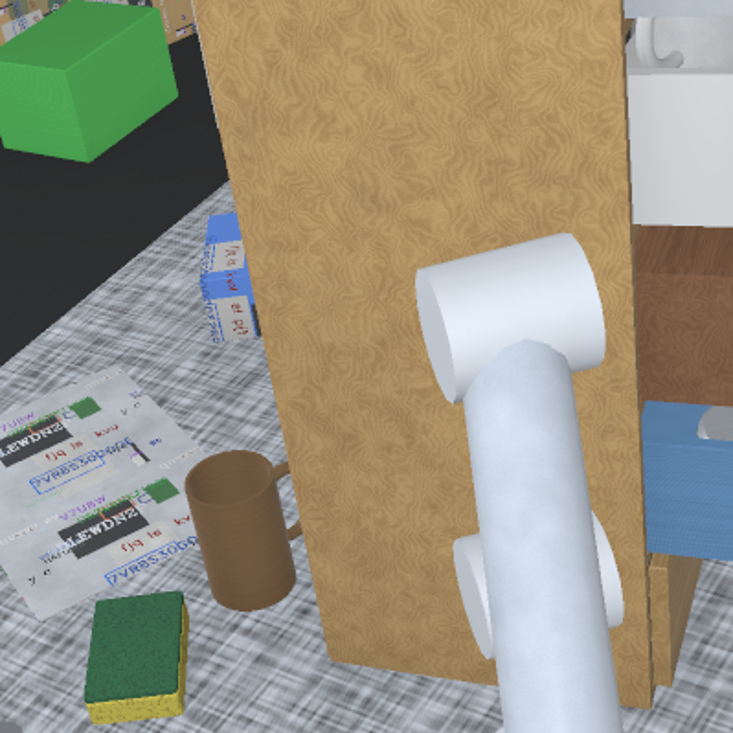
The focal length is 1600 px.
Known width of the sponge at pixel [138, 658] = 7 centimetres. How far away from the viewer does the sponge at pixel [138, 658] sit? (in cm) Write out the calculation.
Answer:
True span = 7.0 cm (given)
Edge pixels: (89, 654), (186, 660)
Span in pixels = √((186 - 89)² + (660 - 654)²) = 97 px
Depth = focal length · true span / span in pixels = 1600 · 7.0 / 97 = 115.5 cm
